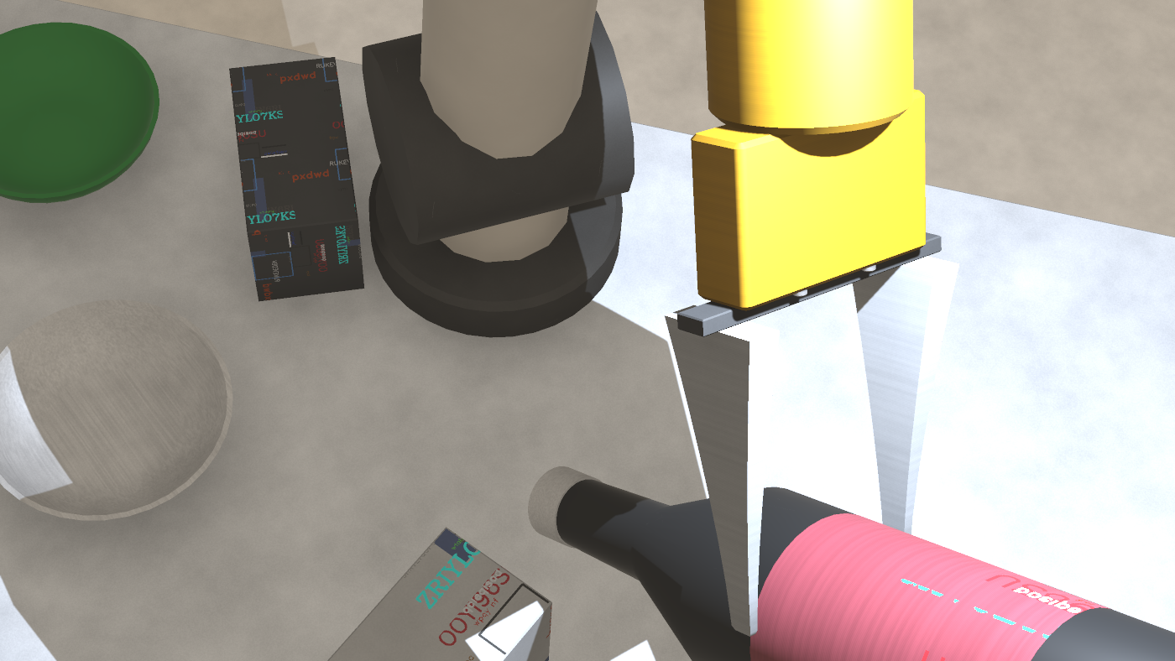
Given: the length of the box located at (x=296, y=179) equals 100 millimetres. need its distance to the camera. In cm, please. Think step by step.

Physical size = 10.0 cm (your figure)
Endpoints: (284, 62), (310, 294)
Size in pixels = √((310 - 284)² + (294 - 62)²) = 233 px
Focal length ≈ 2140 px
Distance = focal length · physical size / size in pixels = 2140 · 10.0 / 233 = 91.8 cm
